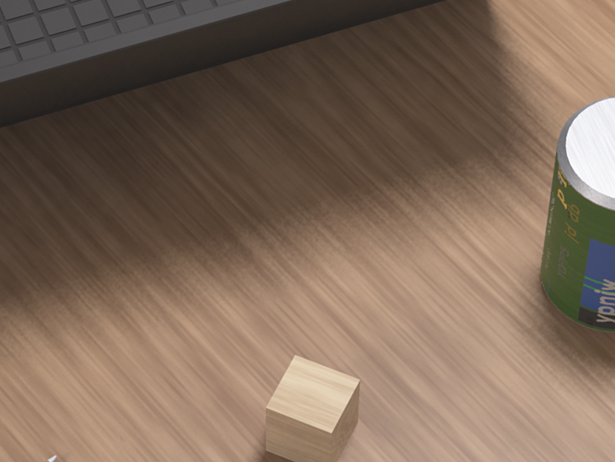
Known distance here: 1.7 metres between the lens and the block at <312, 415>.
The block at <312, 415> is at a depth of 1.7 metres.
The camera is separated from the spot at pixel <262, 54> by 1.93 metres.
